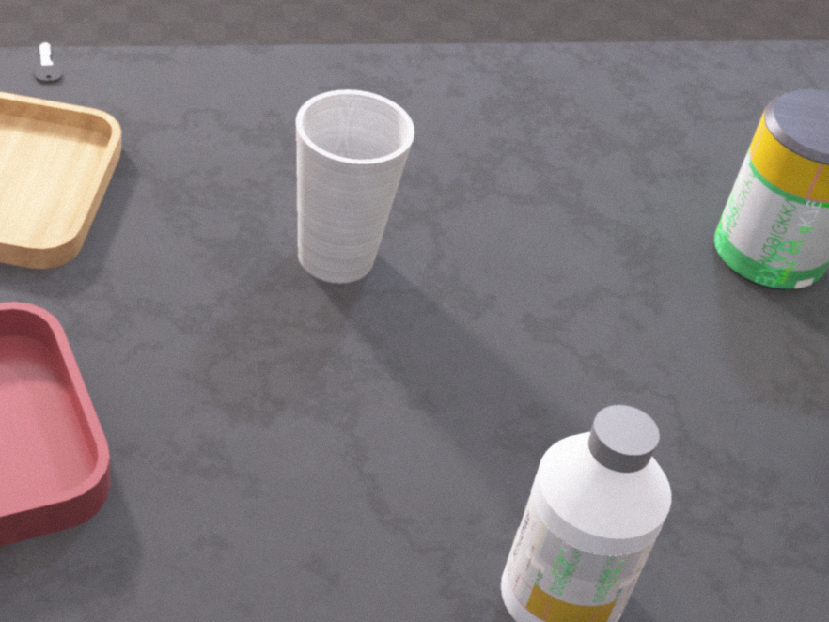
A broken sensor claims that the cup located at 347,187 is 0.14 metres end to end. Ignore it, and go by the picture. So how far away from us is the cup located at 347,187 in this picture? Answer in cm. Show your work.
Real span: about 11.7 cm
Opposite edges: (355, 91), (355, 280)
Apparent span = 280 - 91 = 189 px
Focal length: about 1430 px
Depth = focal length * real span / apparent span = 1430 * 11.7 / 189 = 88.5 cm
